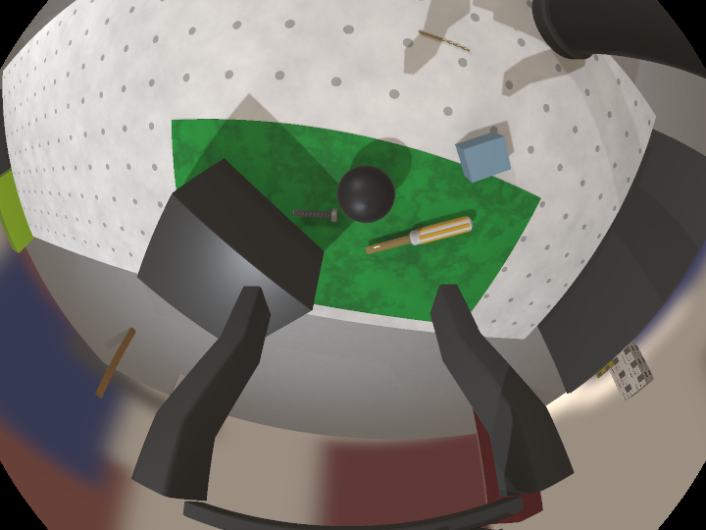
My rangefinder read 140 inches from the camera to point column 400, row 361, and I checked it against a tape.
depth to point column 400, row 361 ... 140 inches
